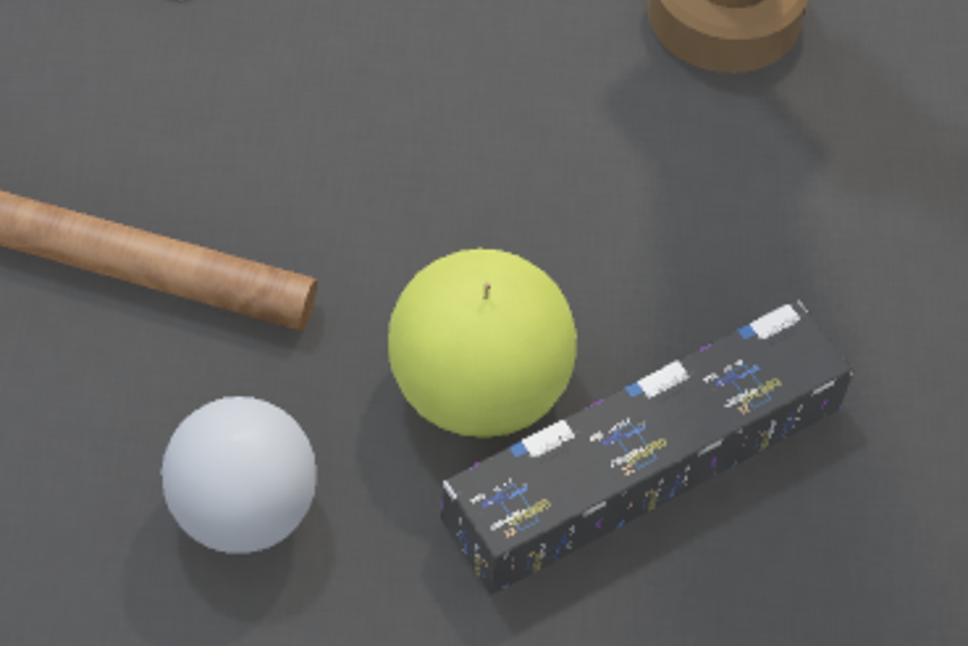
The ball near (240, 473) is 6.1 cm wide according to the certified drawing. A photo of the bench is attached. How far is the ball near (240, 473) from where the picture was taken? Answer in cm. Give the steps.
Physical size = 6.1 cm (as stated)
Edge pixels: (184, 529), (292, 421)
Apparent size = sqrt((292 - 184)^2 + (529 - 421)^2) = 153 px
Focal length ≈ 2390 px
Distance from the camera = focal length * physical size / apparent size = 2390 * 6.1 / 153 = 95.3 cm
